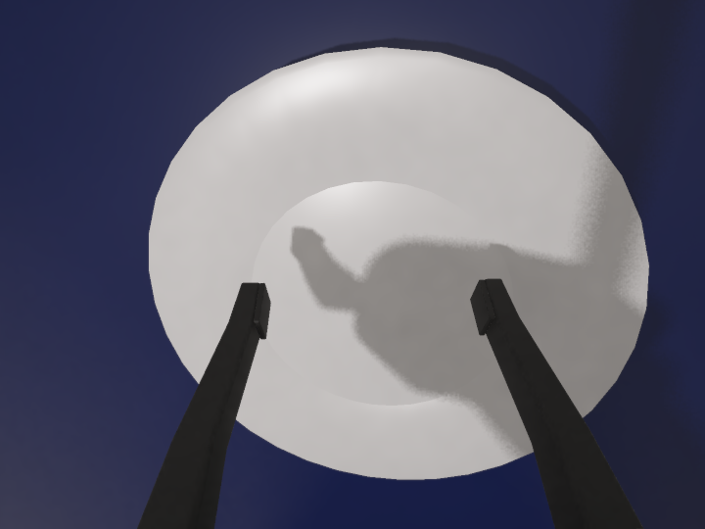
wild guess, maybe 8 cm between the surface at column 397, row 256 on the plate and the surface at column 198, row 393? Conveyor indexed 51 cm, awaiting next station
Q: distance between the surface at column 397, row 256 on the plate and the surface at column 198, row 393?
10 cm.
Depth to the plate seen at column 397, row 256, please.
17 cm.
